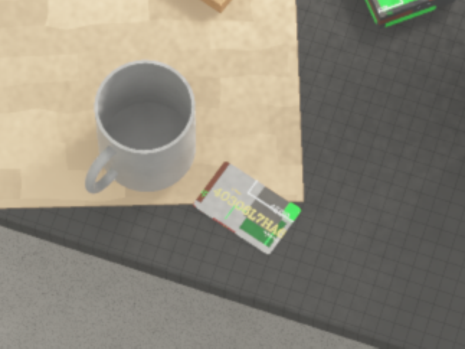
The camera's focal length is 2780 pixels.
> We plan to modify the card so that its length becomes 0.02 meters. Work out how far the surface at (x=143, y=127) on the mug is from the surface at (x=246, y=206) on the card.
0.12 meters
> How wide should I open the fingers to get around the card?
0.05 meters
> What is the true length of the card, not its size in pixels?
0.08 meters
